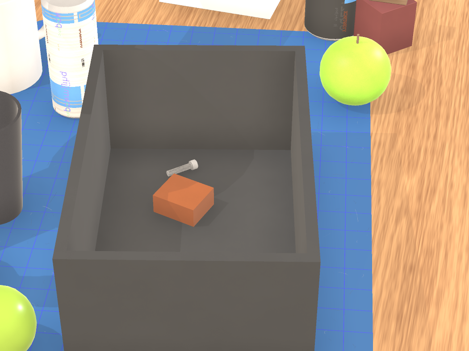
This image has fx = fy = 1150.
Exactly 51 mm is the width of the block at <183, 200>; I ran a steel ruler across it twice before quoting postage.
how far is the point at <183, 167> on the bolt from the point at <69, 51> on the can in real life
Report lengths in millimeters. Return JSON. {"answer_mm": 166}
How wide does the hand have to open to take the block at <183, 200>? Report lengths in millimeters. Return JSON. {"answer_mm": 51}
